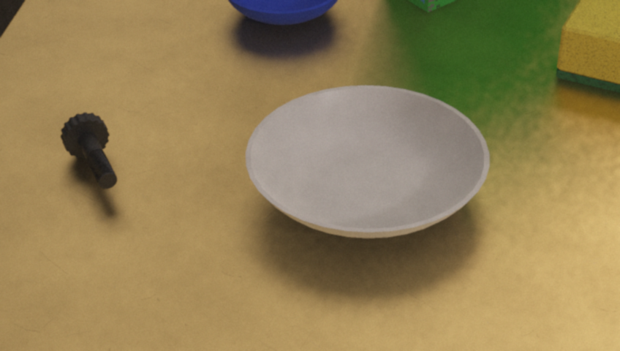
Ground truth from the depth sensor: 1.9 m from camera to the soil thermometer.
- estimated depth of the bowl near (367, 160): 0.752 m
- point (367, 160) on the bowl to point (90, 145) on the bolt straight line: 0.169 m
